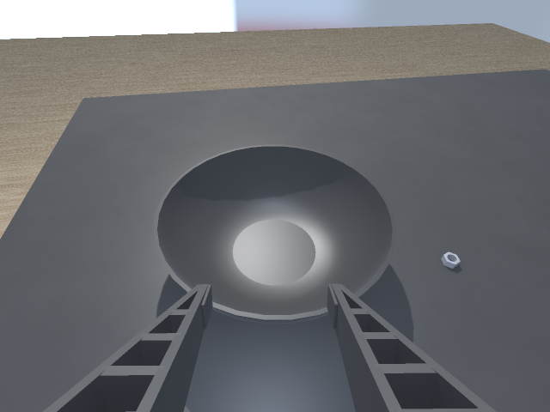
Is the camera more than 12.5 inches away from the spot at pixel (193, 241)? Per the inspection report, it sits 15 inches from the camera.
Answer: yes
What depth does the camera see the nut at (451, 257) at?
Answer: roughly 15.8 inches
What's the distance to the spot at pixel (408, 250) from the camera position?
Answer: roughly 16.3 inches
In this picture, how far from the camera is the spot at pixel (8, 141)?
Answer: roughly 111.9 inches
